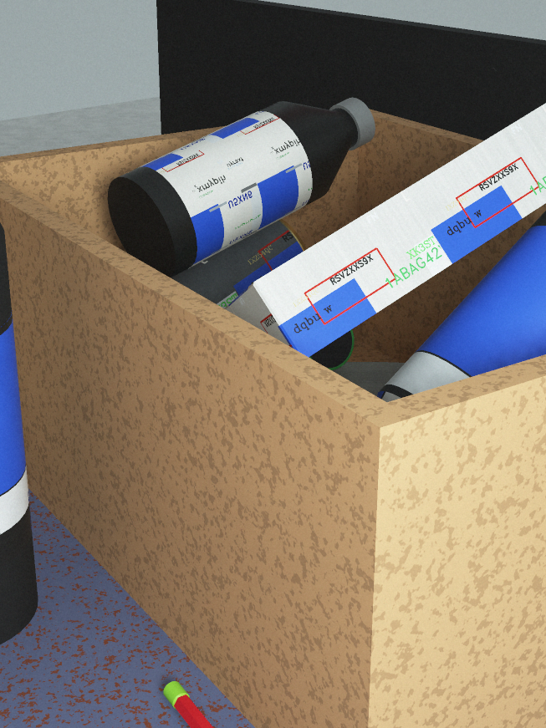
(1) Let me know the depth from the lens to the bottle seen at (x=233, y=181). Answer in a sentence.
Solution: That's 65.5 cm.
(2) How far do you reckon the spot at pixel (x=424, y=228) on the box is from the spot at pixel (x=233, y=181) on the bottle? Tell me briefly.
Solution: Just about 19.3 cm.
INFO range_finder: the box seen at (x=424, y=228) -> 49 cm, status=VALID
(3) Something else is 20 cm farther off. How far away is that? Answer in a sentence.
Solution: Going by the figure you gave, it's 69 cm.
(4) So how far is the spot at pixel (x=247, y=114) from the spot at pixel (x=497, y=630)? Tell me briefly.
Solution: Straight line: 91.1 cm.
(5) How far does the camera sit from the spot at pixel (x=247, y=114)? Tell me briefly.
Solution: Depth: 126.7 cm.
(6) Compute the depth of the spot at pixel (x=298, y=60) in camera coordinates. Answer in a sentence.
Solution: That's 118.3 cm.
